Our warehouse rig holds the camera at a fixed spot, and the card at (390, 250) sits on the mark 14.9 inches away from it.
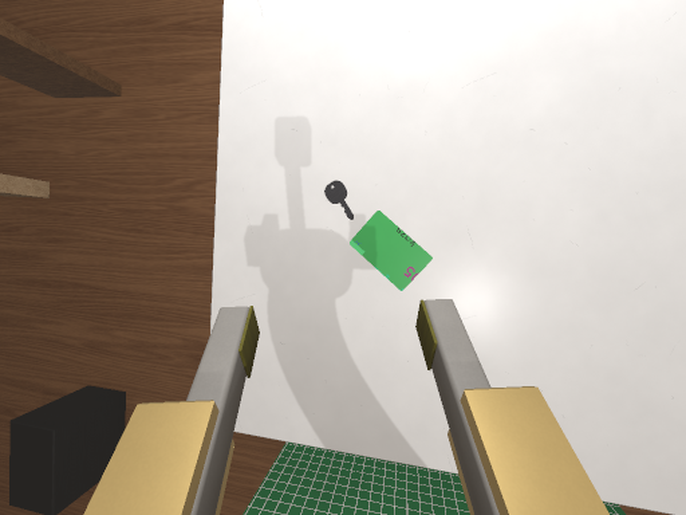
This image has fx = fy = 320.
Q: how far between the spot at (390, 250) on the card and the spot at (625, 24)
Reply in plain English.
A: It comes to 12.8 inches.
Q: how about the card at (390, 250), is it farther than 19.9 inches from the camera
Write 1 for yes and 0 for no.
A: 0
